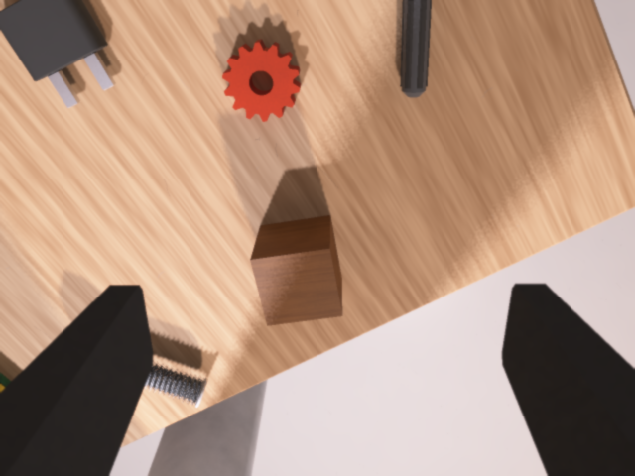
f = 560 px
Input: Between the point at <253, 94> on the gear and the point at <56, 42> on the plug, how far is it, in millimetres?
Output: 97 mm
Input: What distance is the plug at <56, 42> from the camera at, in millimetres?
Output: 269 mm
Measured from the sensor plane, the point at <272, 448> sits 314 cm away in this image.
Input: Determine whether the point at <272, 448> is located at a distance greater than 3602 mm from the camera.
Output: no
